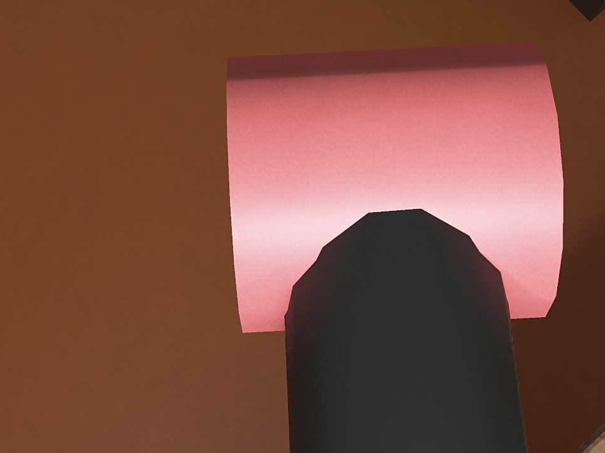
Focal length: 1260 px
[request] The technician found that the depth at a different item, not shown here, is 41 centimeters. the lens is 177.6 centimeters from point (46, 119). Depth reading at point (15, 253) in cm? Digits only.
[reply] 174.1
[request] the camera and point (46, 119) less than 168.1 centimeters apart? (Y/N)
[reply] N.
